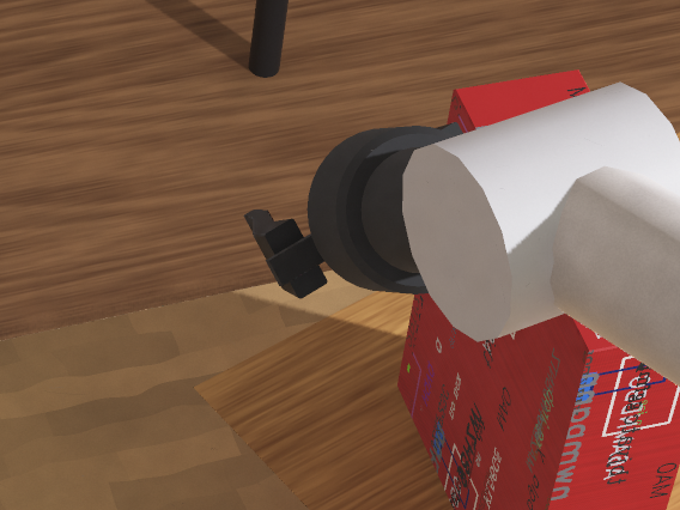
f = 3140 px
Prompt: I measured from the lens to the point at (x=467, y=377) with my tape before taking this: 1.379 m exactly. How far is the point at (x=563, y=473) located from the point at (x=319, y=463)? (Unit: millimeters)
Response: About 175 mm.

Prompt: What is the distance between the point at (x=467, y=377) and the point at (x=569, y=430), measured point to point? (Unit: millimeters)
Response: About 113 mm.

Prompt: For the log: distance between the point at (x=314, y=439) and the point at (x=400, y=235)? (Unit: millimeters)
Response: About 438 mm.

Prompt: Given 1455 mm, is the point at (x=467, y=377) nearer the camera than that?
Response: Yes.

